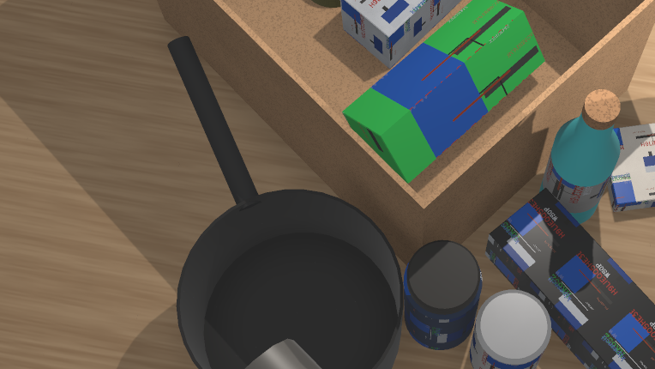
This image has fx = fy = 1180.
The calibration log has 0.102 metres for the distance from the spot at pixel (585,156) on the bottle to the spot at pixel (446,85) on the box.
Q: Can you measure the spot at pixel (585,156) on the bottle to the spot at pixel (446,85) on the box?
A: 0.102 metres
